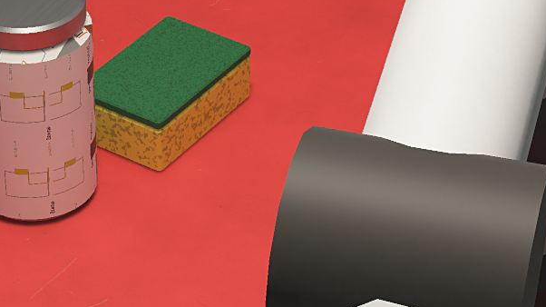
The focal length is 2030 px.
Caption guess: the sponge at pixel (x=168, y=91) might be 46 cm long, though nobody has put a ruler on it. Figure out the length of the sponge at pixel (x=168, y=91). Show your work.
Depth ~ 125.6 cm
Endpoints: (99, 145), (225, 37)
Apparent size = sqrt((225 - 99)**2 + (145 - 37)**2) = 166 px
Real size = depth * apparent size / focal length = 125.6 * 166 / 2030 = 10.3 cm
